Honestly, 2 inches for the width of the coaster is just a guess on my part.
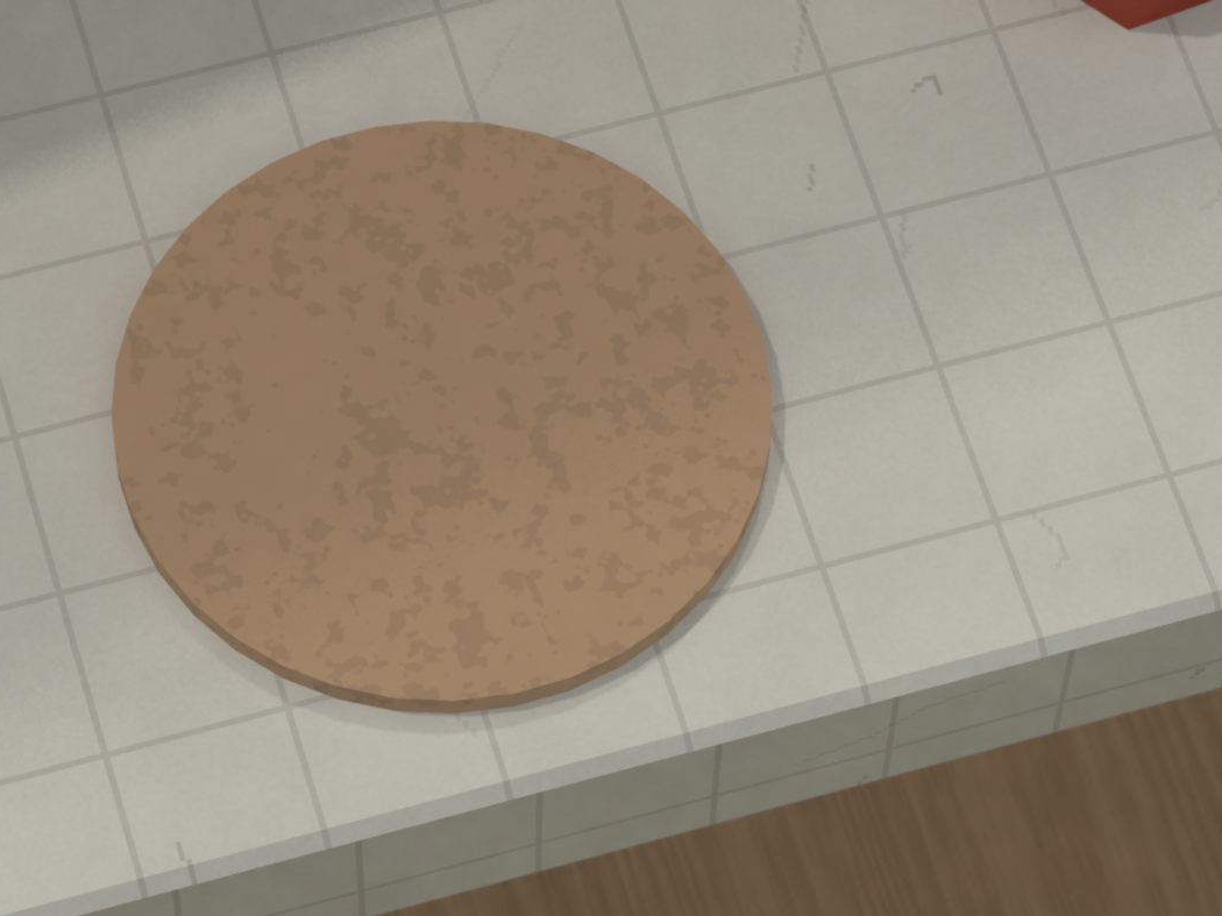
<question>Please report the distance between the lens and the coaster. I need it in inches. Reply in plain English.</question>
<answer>Around 29 inches.</answer>
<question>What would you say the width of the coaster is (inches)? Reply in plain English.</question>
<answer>Looks like 4 inches.</answer>
